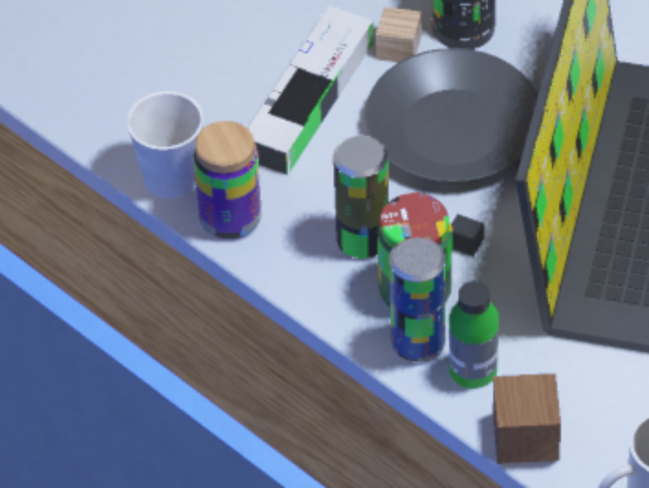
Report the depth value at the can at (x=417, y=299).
approximately 3.14 m

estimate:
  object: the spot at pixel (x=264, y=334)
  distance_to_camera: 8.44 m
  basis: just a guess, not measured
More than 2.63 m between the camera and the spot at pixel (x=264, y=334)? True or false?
true

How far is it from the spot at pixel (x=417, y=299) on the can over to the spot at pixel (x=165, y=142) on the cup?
approximately 0.37 m

